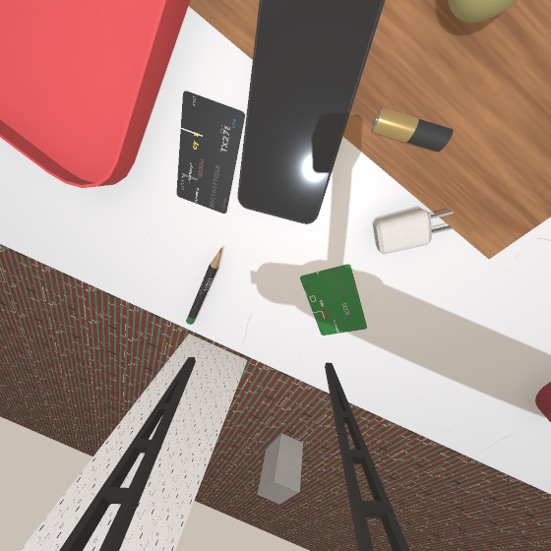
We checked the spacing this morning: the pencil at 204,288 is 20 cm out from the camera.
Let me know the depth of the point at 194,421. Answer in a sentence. The camera is 79.2 cm from the point at 194,421.
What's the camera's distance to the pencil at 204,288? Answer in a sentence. The depth is 20 cm.
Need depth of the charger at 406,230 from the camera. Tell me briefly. 13.4 cm.
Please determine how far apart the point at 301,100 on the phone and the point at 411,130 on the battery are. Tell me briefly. Straight line: 6.4 cm.
